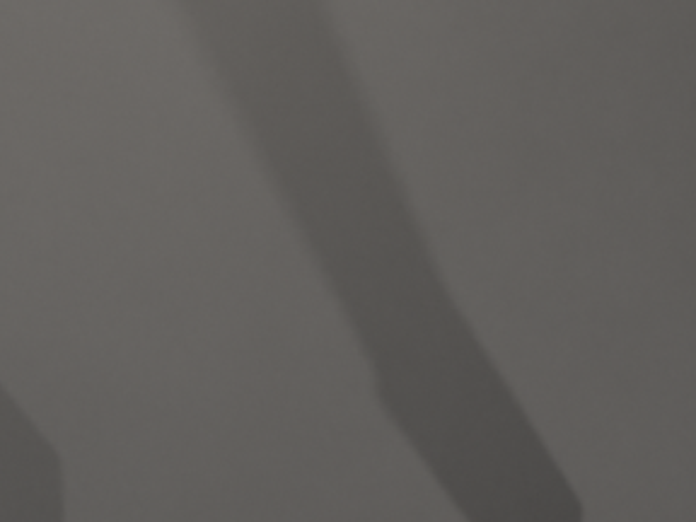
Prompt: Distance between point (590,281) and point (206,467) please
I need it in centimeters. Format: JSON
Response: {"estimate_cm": 4.6}

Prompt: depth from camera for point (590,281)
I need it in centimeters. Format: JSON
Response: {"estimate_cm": 13.3}

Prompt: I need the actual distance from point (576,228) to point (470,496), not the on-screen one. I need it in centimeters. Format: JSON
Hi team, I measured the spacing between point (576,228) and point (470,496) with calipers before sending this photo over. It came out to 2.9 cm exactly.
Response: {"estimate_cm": 2.9}

